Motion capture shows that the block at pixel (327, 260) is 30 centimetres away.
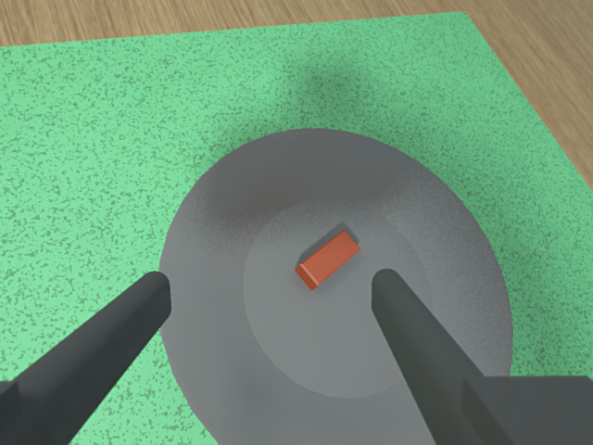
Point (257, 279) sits 29.8 centimetres from the camera.
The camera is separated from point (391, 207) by 35.5 centimetres.
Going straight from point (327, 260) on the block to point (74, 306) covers 17.7 centimetres.
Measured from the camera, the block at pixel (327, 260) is 30 centimetres away.
